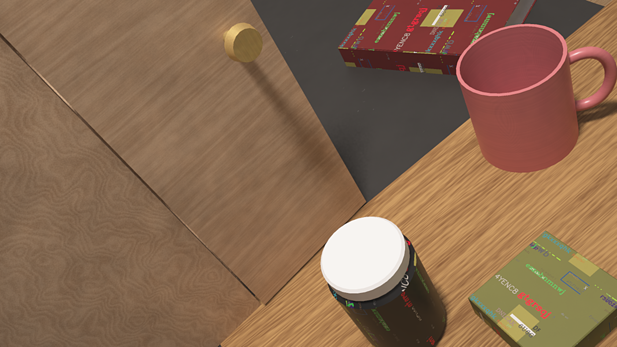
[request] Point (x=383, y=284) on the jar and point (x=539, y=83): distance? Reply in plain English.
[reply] Close to 21 centimetres.
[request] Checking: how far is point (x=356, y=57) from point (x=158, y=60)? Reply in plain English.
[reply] ~38 centimetres
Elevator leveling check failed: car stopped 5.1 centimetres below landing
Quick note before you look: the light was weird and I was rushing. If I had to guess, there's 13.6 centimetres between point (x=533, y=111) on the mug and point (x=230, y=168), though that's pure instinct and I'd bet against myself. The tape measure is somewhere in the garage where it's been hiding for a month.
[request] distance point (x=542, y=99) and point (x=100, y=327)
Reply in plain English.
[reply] I get 40.3 centimetres.
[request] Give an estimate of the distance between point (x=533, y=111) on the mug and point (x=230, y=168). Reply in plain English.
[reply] 25.3 centimetres or so.
